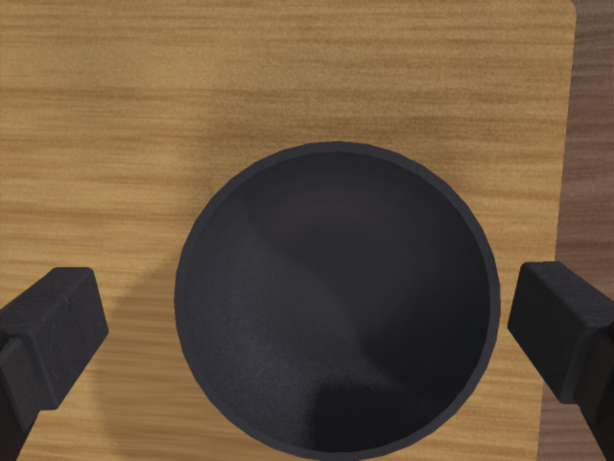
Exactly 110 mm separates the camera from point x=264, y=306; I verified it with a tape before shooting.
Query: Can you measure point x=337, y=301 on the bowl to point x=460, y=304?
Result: Roughly 30 mm
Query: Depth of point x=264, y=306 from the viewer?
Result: 110 mm
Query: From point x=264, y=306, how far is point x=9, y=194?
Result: Roughly 77 mm
